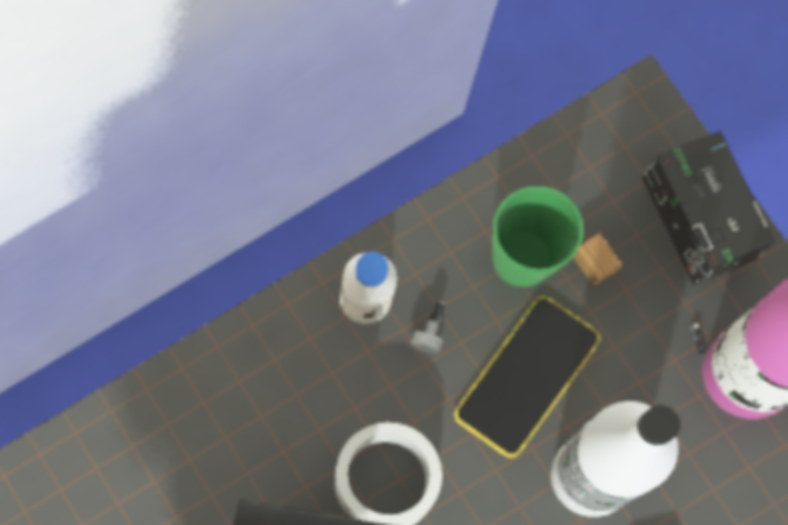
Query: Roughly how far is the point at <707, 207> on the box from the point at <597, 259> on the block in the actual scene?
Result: They're about 11 cm apart.
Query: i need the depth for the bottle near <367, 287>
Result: Estimated at 158 cm.
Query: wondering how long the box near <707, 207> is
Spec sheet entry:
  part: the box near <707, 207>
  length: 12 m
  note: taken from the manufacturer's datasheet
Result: That 12 m doesn't fit this picture. I'd estimate 12 cm.
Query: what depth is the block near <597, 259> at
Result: Estimated at 165 cm.
